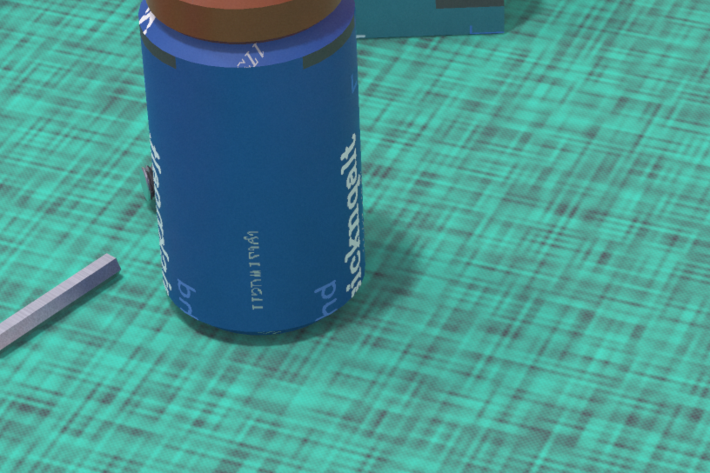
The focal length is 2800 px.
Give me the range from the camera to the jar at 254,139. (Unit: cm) 81.6
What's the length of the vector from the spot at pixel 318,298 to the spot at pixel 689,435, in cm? 12.1
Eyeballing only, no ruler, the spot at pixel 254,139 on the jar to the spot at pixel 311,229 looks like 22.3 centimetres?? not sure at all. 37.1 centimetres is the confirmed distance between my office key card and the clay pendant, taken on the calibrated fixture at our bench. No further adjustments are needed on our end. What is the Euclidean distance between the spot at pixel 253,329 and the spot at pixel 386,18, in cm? 18.1
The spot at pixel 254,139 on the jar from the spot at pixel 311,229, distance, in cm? 4
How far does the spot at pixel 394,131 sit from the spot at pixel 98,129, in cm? 10.2
